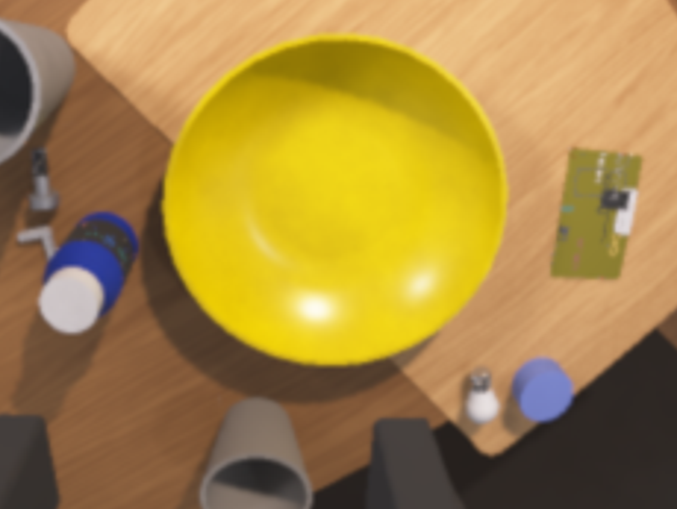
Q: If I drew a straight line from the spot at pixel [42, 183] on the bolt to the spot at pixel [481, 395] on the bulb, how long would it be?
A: approx. 30.6 centimetres
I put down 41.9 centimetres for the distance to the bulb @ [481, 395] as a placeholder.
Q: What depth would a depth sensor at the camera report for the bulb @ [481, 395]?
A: approx. 45.9 centimetres
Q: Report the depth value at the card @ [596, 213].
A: approx. 44.1 centimetres
